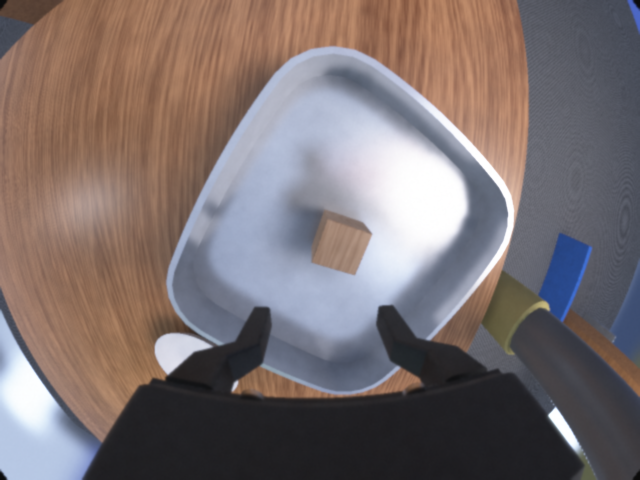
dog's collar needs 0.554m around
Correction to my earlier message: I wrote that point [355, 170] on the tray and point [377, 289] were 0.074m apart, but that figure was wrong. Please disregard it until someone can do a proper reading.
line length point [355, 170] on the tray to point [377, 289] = 0.106m
